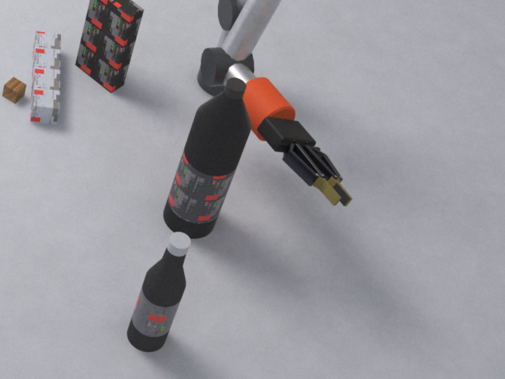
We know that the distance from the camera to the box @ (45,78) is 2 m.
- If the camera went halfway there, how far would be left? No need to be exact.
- 1 m
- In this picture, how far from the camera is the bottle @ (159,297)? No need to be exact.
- 1.7 m
